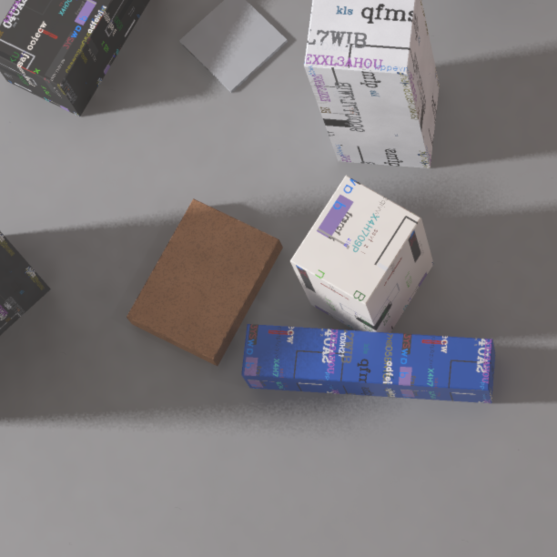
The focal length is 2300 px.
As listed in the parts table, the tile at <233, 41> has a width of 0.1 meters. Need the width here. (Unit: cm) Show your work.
Real span = 10.0 cm, as given
So the width is 10.0 cm.
